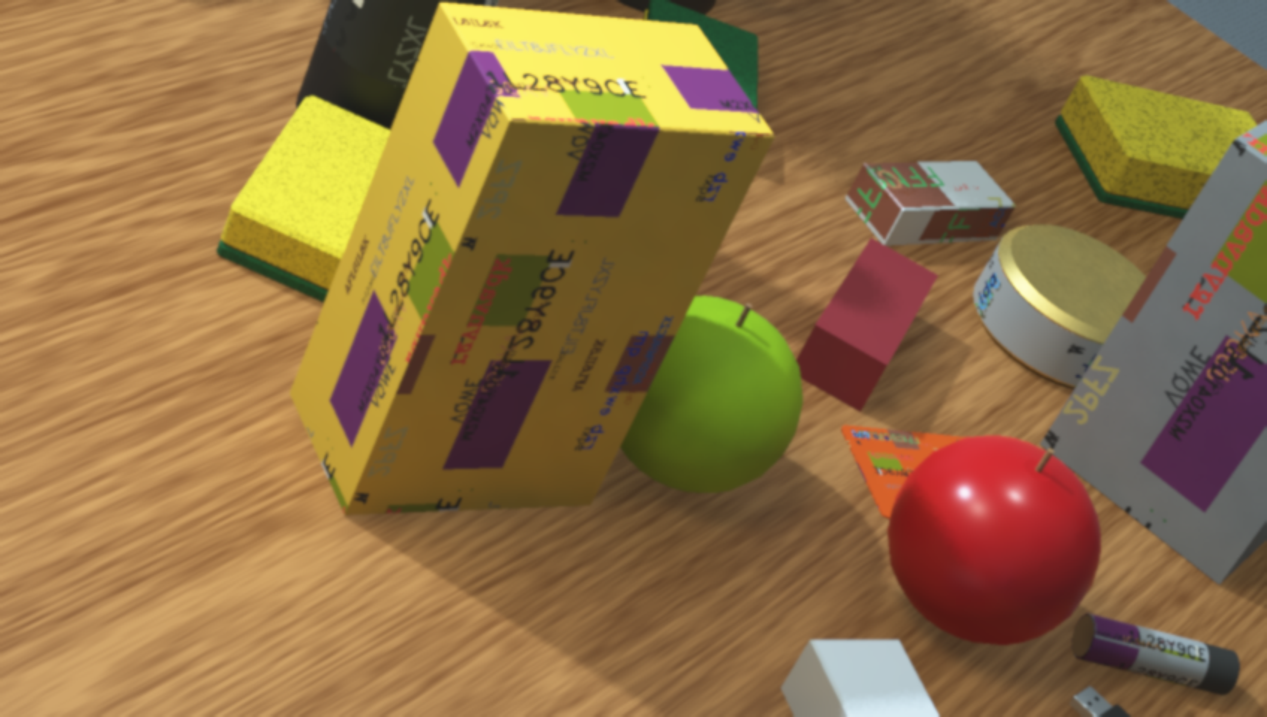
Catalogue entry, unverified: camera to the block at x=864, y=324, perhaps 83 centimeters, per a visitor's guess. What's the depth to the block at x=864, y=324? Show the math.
Real size ≈ 3.4 cm
Edge pixels: (829, 303), (899, 343)
Size in the image = √((899 − 829)² + (343 − 303)²) = 81 px
Focal length ≈ 2410 px
Distance = focal length × real size / size in the image = 2410 × 3.4 / 81 = 101.2 cm
